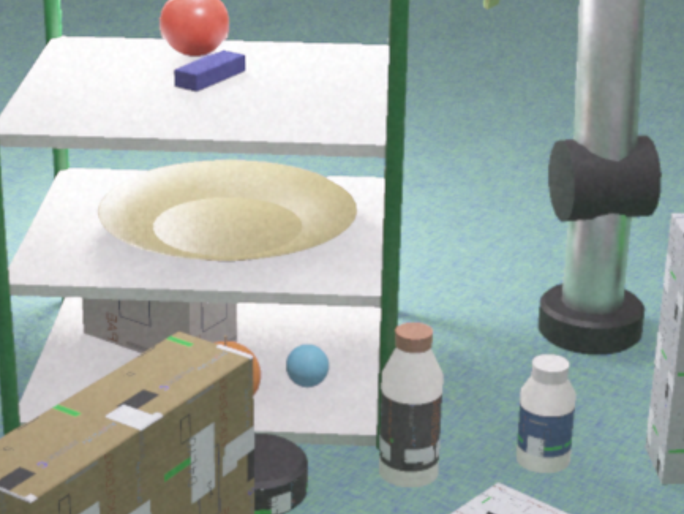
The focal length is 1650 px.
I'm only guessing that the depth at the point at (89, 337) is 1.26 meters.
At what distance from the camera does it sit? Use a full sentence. The range from the camera to the point at (89, 337) is 1.58 meters.
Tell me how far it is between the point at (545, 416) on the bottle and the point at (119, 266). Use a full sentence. A straight line from the point at (545, 416) on the bottle to the point at (119, 266) would be 0.38 meters long.
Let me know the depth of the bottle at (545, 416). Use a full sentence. The scene depth at the bottle at (545, 416) is 1.37 meters.
